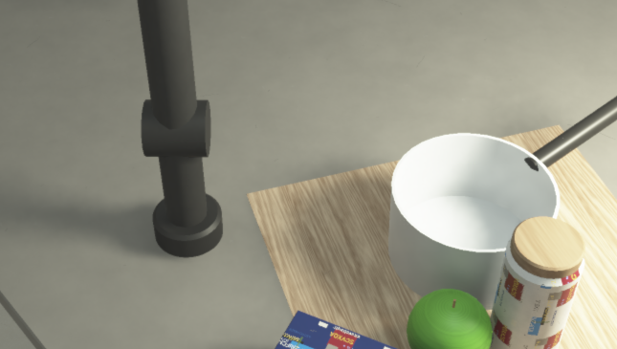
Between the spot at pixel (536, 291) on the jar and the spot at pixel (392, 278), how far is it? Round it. 20 cm
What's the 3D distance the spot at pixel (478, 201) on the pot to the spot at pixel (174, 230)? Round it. 35 cm
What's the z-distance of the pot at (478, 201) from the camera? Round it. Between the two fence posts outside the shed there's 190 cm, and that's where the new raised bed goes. 109 cm
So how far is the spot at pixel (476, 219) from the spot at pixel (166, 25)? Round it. 43 cm
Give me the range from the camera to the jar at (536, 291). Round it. 85 cm
